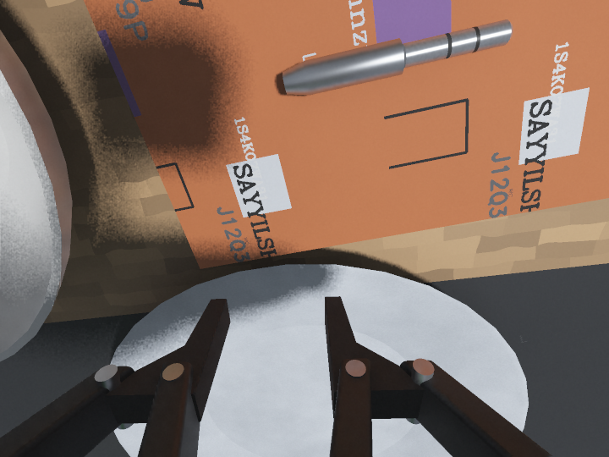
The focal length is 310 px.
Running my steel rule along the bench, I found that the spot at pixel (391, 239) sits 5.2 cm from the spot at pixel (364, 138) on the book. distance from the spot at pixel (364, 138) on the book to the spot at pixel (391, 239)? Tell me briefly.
From what you told me, 5.2 cm.
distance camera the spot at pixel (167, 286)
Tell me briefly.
That's 14.1 cm.
